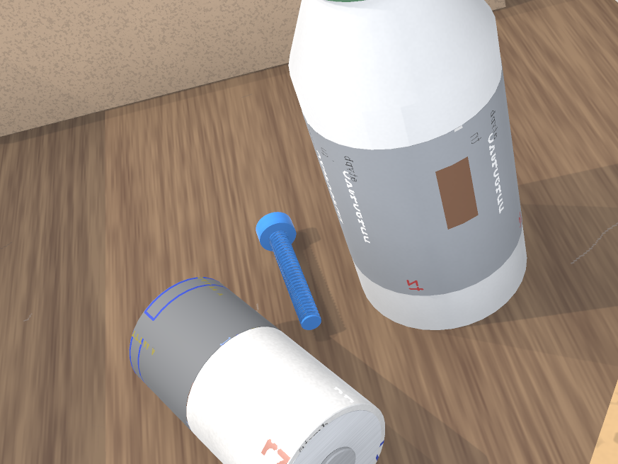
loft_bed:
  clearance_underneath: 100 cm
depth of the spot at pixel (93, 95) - 34 cm.
